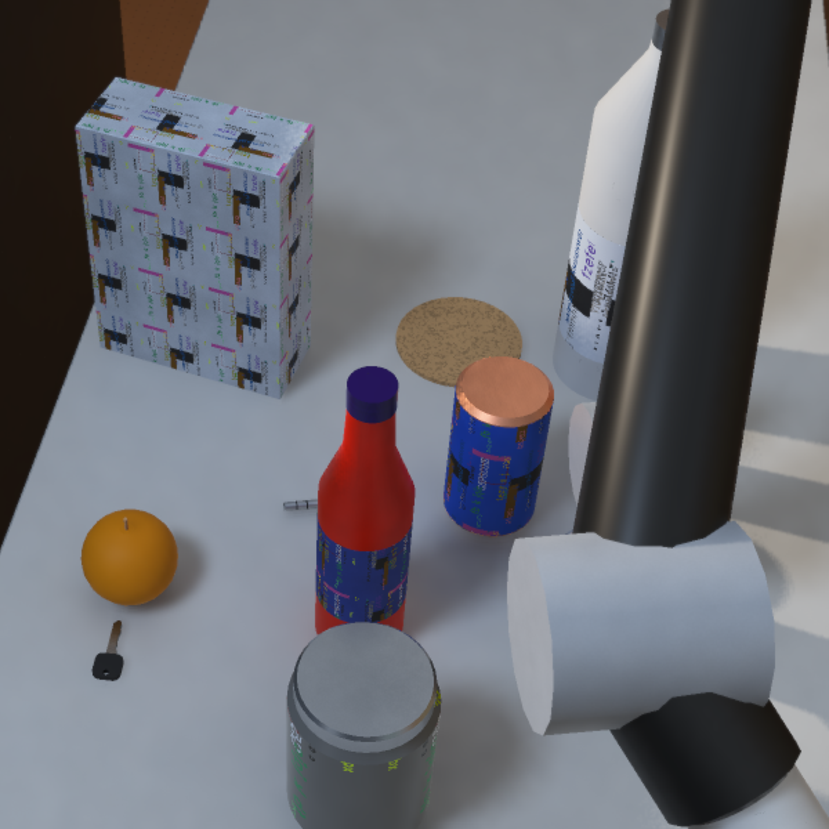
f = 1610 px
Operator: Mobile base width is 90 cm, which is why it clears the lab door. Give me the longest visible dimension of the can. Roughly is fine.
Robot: 13 cm
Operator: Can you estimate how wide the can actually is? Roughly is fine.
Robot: 6 cm
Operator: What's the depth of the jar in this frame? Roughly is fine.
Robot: 89 cm
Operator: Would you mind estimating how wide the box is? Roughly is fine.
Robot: 17 cm
